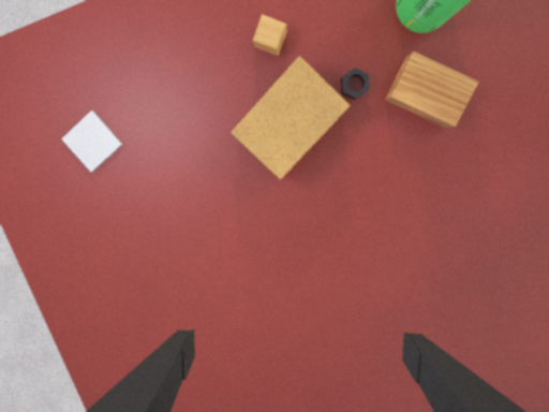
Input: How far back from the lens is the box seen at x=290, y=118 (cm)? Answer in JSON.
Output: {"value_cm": 34.2}
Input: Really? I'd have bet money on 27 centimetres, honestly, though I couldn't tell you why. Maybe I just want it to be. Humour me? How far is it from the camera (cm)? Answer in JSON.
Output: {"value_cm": 34.2}
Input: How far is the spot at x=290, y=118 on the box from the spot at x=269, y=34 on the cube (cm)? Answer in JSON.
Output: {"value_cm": 8.4}
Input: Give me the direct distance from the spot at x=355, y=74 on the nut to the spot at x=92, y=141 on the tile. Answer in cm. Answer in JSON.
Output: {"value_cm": 28.2}
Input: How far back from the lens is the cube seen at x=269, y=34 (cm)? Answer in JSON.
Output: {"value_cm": 35.1}
